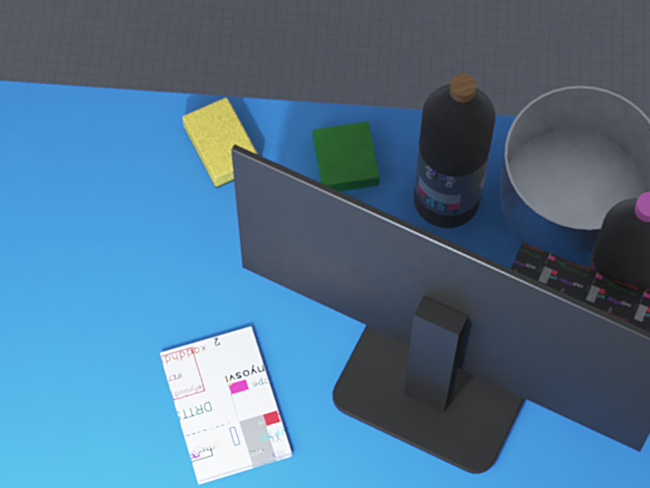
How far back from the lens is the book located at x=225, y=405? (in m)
~2.4 metres
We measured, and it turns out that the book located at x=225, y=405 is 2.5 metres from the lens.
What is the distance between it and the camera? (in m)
2.5 metres
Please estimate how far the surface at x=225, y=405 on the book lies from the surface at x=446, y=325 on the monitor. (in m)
~0.4 metres
